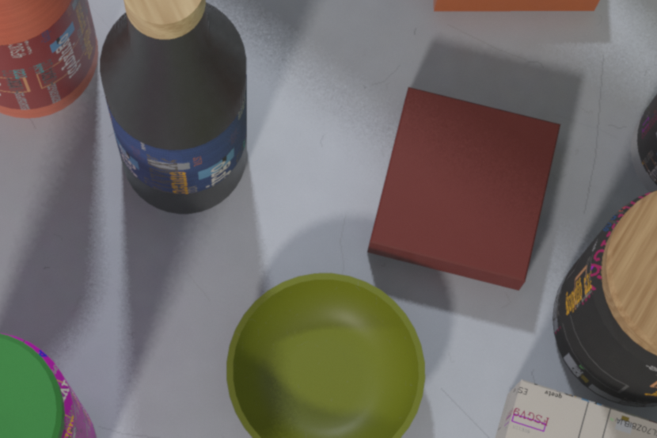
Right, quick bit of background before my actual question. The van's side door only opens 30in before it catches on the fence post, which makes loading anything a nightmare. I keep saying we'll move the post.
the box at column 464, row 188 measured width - 2.9in
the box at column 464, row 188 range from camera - 34.2in
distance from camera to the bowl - 34.2in
